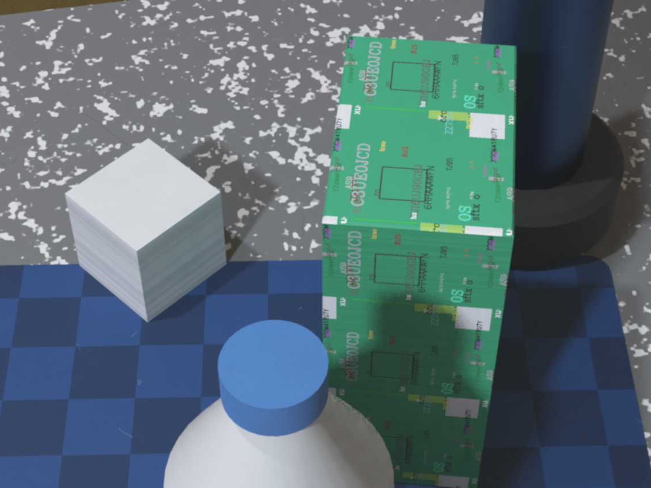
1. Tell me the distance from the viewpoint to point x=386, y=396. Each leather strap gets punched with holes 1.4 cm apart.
53.3 cm.
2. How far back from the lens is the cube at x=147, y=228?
60.7 cm.
